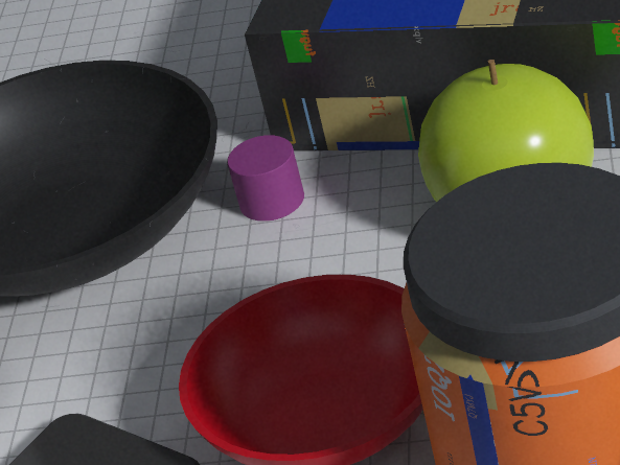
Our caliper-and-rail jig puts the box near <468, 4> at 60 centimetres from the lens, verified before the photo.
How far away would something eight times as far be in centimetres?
480 centimetres
